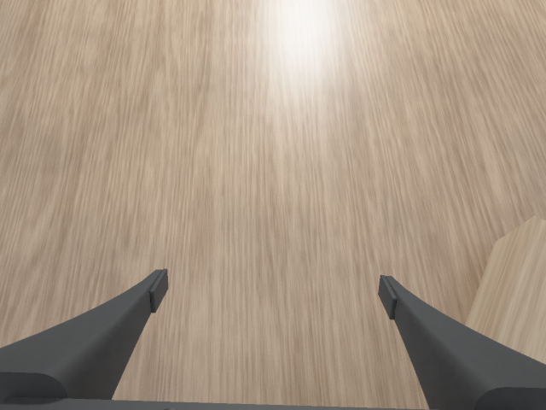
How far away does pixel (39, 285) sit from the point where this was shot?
approx. 19.2 cm
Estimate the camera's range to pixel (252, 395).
approx. 16.9 cm
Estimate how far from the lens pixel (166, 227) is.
approx. 20.4 cm
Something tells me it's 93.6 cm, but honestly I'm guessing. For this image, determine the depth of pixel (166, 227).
approx. 20.4 cm
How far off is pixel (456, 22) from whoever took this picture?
approx. 26.4 cm
